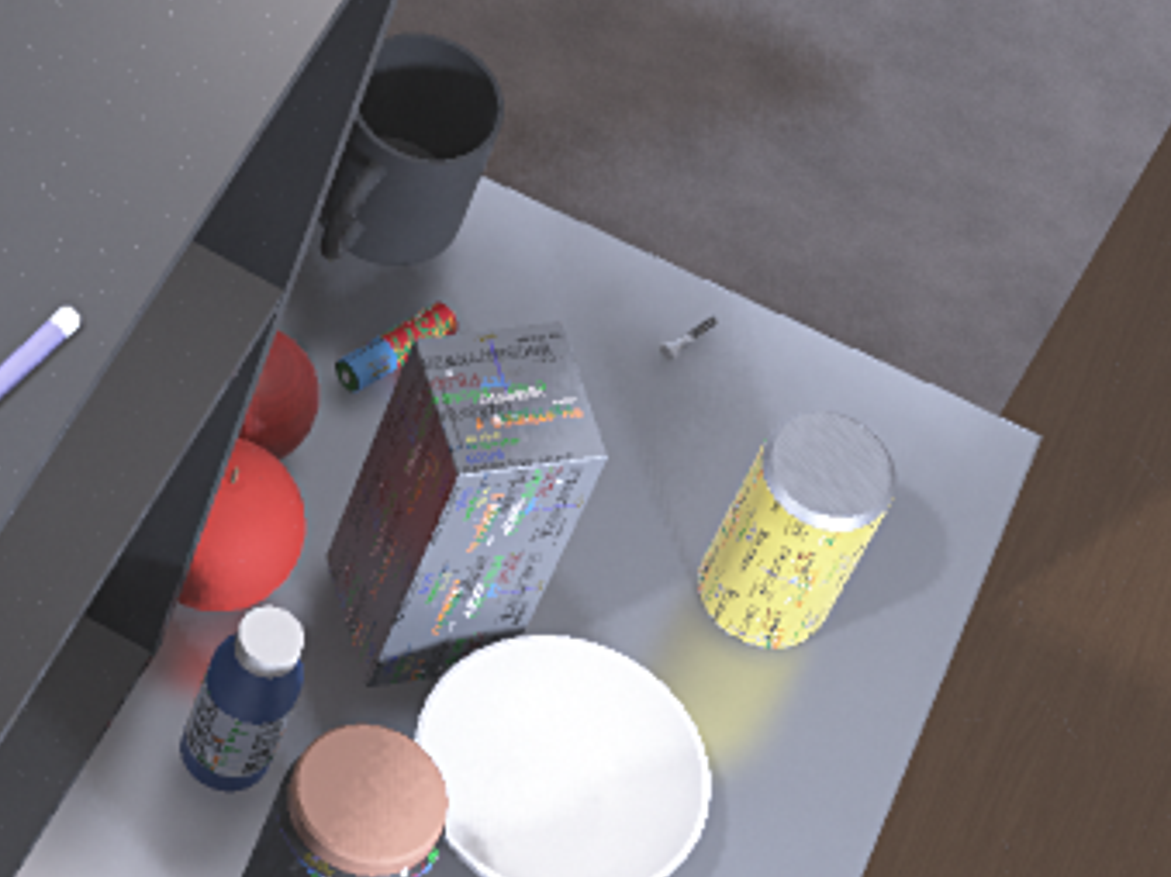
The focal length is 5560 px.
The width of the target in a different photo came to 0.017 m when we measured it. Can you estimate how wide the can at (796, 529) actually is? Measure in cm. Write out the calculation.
Distance ≈ 262.9 cm
Endpoints: (738, 499), (854, 560)
Span in the image = √((854 - 738)² + (560 - 499)²) = 131 px
Actual span = distance · span in the image / focal length = 262.9 · 131 / 5560 = 6.2 cm
